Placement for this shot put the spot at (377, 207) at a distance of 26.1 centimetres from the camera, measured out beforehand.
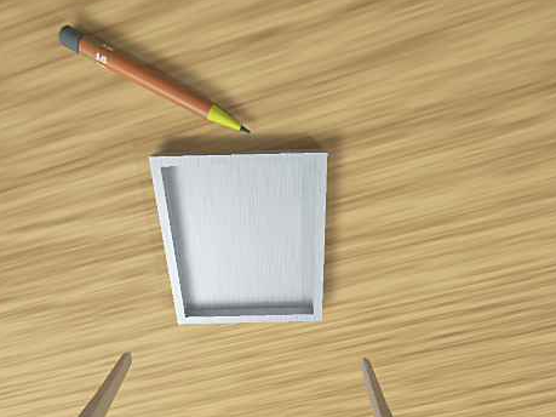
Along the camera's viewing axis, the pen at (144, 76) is 21.9 centimetres out.
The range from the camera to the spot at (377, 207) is 26.1 centimetres.
